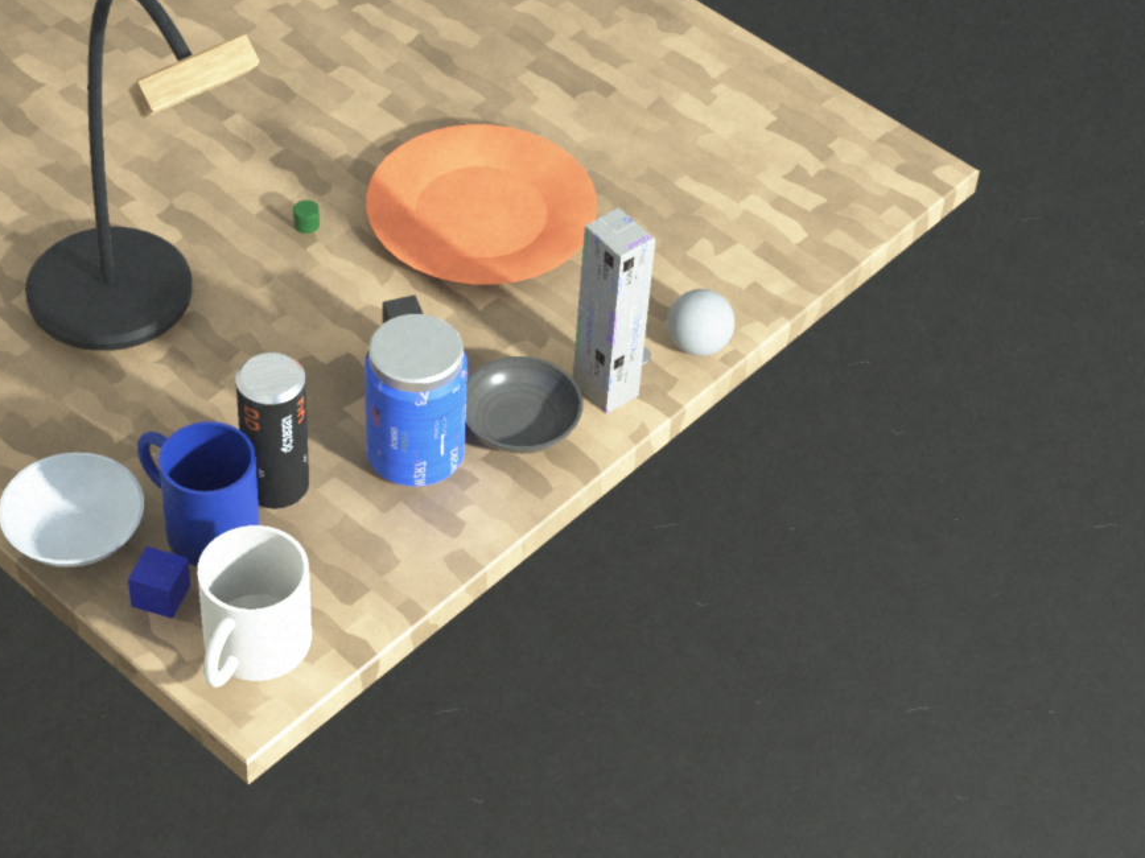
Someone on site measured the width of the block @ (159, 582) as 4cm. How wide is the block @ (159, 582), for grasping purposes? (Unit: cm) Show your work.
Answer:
Actual span ≈ 4.0 cm (your figure)
So the width is 4.0 cm.
